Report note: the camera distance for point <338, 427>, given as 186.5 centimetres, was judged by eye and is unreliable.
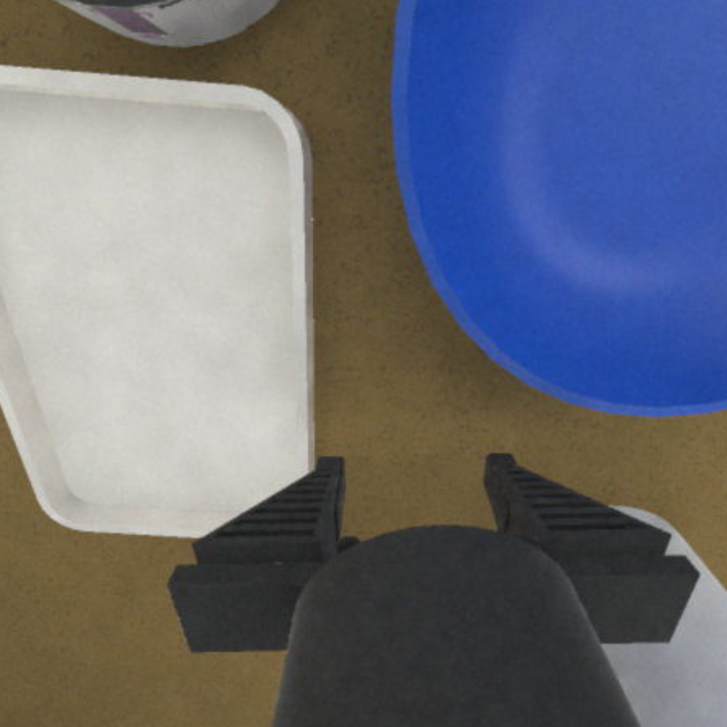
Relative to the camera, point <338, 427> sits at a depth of 15.9 centimetres.
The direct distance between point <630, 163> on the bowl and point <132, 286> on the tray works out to 15.1 centimetres.
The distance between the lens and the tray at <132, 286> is 14 centimetres.
